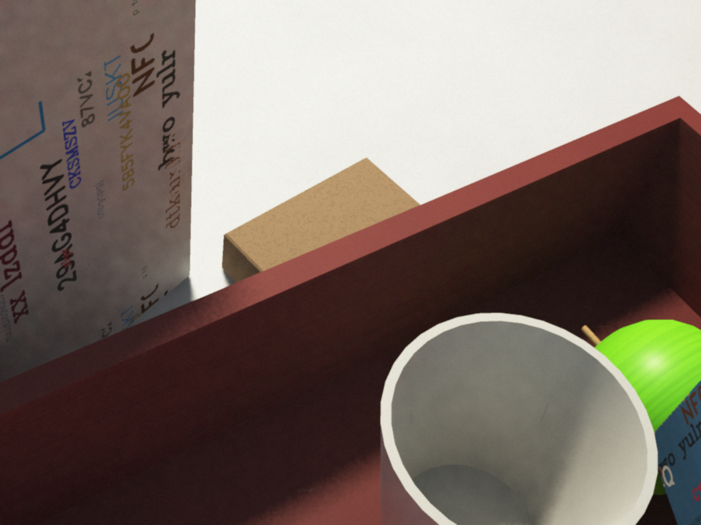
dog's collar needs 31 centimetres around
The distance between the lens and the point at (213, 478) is 34 centimetres.
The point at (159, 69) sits 30 centimetres from the camera.
